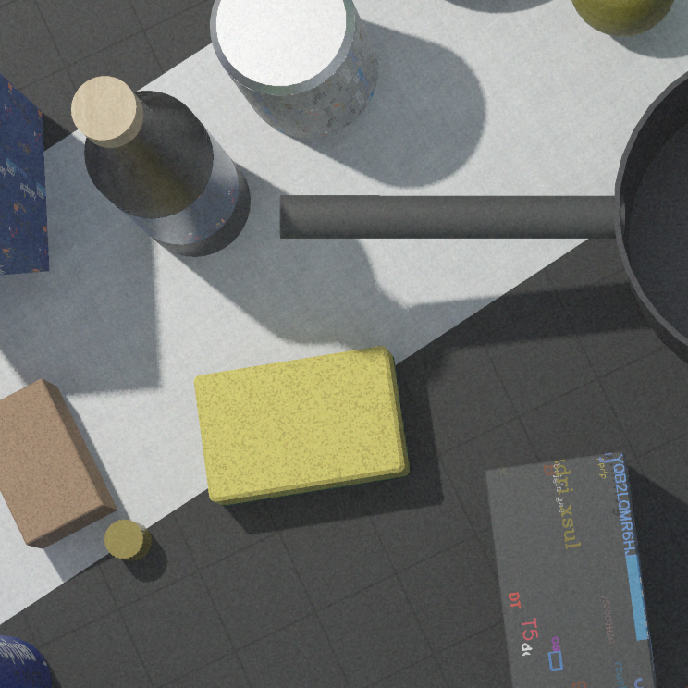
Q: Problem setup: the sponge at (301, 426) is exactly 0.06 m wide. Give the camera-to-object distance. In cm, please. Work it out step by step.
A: Physical size ≈ 6.0 cm (given)
Endpoints: (291, 361), (312, 491)
Size in the image = √((312 − 291)² + (491 − 361)²) = 132 px
Focal length ≈ 2680 px
Distance from the camera = focal length × physical size / size in the image = 2680 × 6.0 / 132 = 121.8 cm
